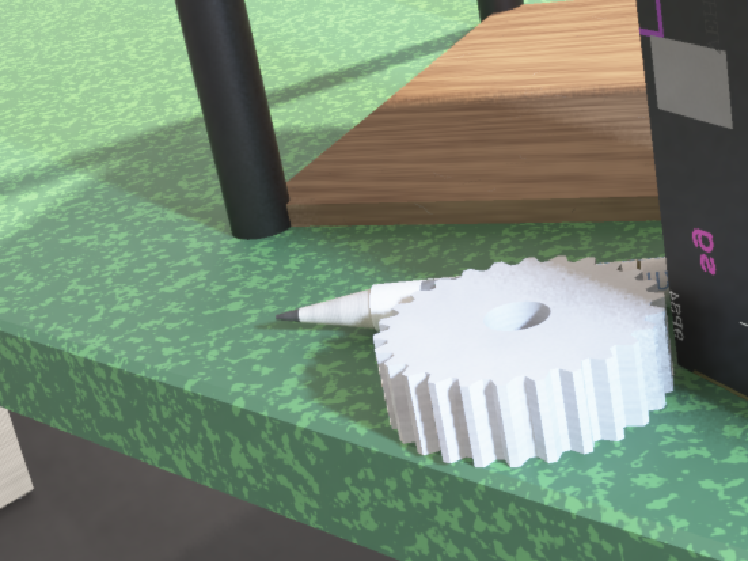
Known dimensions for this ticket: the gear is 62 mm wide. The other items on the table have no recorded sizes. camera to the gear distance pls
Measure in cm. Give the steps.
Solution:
Real span: about 6.2 cm (your figure)
Edge pixels: (382, 383), (668, 341)
Span in the image = sqrt((668 - 382)^2 + (383 - 341)^2) = 289 px
Focal length: about 1470 px
Distance from the camera = focal length * real span / span in the image = 1470 * 6.2 / 289 = 31.5 cm
